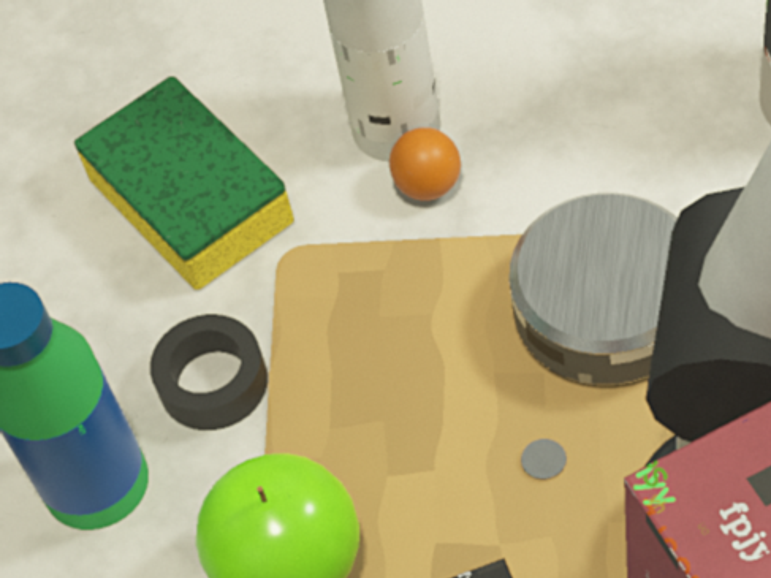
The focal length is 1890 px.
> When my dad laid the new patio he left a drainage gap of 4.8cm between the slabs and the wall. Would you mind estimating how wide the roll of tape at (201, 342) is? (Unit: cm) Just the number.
4.9
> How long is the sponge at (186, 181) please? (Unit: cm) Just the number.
9.5
